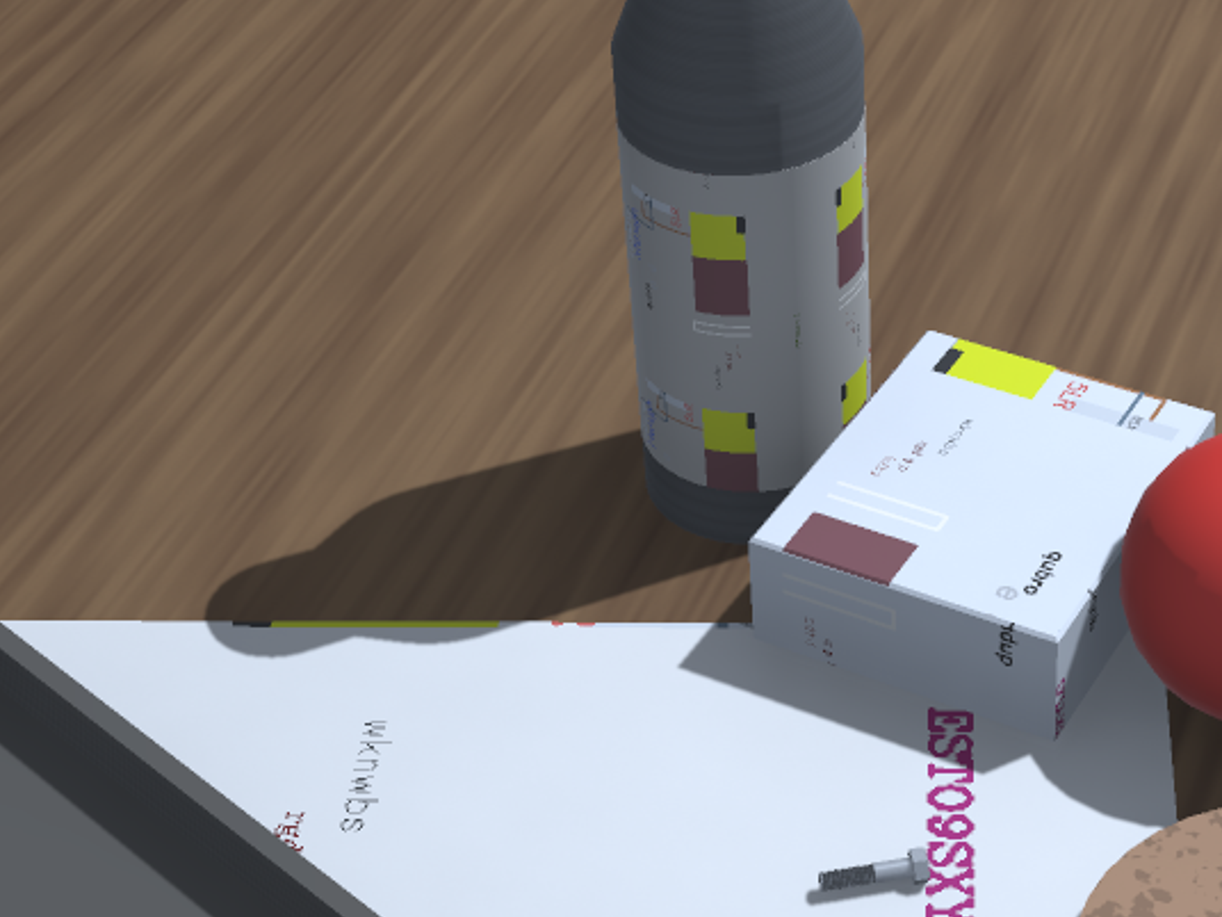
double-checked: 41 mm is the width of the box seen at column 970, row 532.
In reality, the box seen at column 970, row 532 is 41 mm wide.
